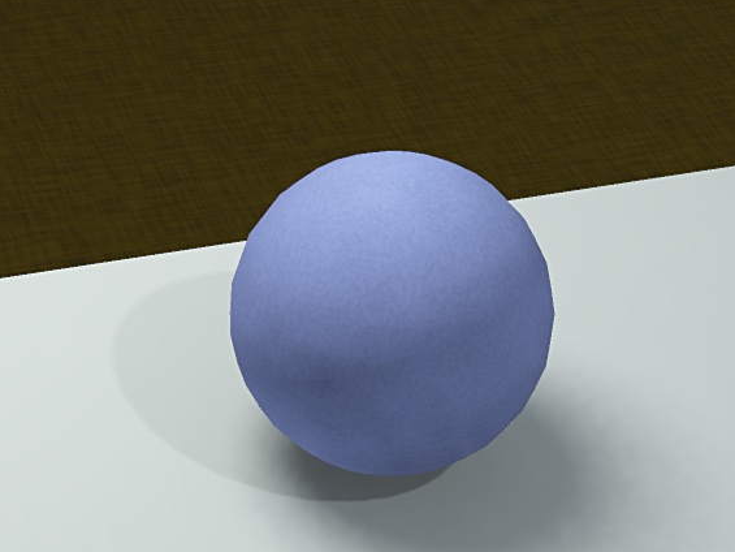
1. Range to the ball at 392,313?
Somewhere near 43.3 centimetres.
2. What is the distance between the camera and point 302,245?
It's 44 centimetres away.
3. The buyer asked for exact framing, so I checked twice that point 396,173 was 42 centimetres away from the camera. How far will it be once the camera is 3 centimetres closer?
Going by the figure you gave, it's 39 centimetres.
